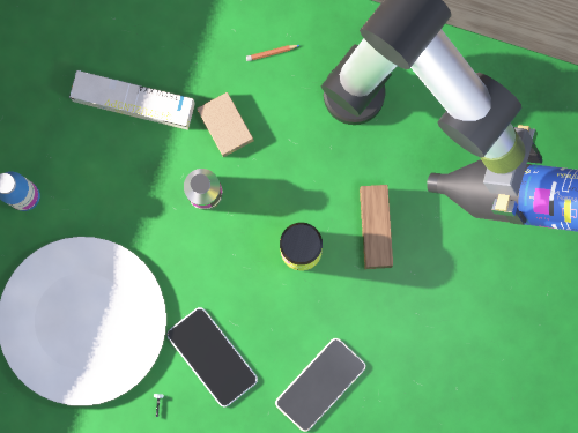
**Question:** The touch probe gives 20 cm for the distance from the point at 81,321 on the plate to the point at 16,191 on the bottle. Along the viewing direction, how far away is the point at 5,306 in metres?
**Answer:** It's 1.89 metres away.

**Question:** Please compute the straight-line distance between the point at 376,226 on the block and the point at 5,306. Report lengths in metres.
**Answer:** 0.49 metres

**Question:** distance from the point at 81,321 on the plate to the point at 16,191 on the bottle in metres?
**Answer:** 0.2 metres

